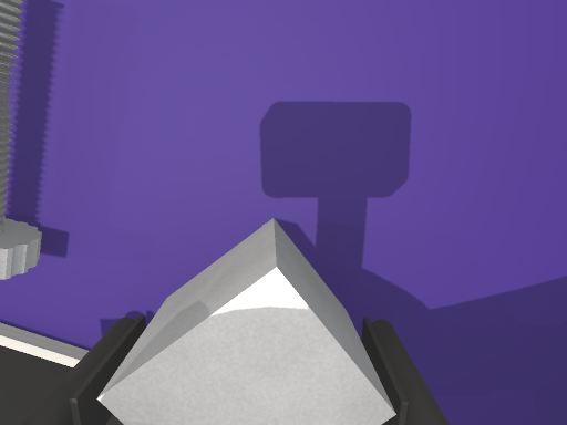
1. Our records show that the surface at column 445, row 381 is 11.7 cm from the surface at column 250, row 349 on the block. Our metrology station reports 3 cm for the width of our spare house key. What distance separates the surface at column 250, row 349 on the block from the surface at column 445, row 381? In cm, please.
11.7 cm
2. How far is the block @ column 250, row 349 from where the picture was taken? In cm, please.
7.9 cm
